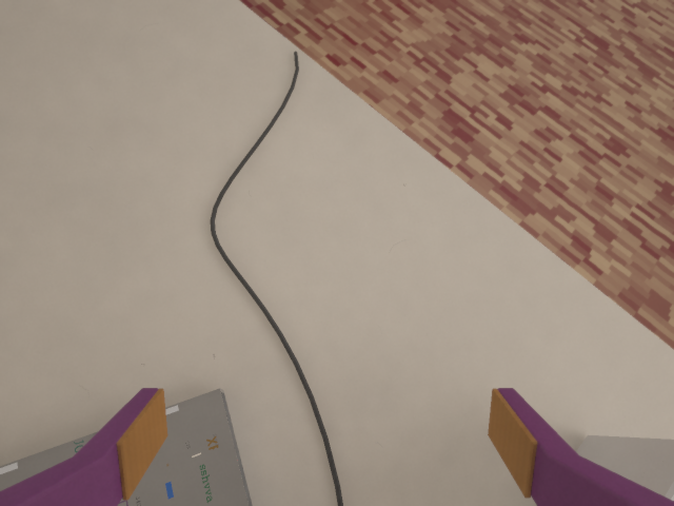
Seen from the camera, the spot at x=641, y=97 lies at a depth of 145 centimetres.
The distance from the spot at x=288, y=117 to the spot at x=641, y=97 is 167 centimetres.
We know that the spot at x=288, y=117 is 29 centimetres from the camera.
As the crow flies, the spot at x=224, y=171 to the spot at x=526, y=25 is 157 centimetres.
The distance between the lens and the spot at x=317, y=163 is 28 centimetres.
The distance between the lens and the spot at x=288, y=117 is 29 centimetres.
